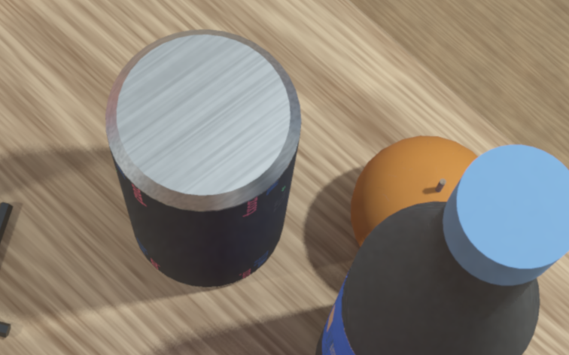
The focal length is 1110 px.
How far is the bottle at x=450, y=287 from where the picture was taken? 0.285 m
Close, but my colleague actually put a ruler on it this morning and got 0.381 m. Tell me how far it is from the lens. 0.381 m
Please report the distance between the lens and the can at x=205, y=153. 0.496 m
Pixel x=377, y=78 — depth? 0.69 m
